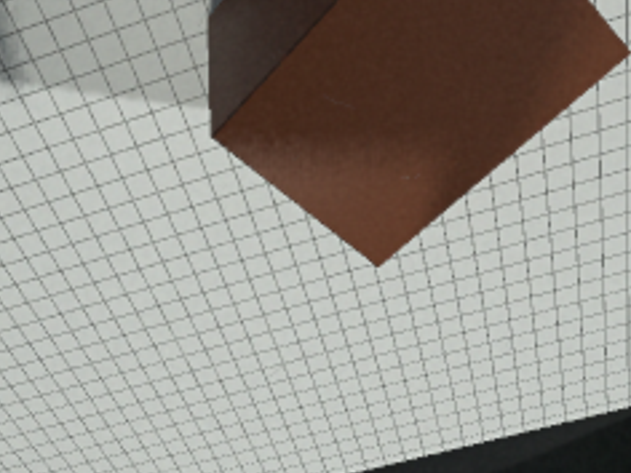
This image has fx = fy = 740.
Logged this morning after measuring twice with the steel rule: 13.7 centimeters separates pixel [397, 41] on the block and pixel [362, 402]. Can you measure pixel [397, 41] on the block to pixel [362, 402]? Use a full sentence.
The straight-line distance between pixel [397, 41] on the block and pixel [362, 402] is 13.7 centimeters.
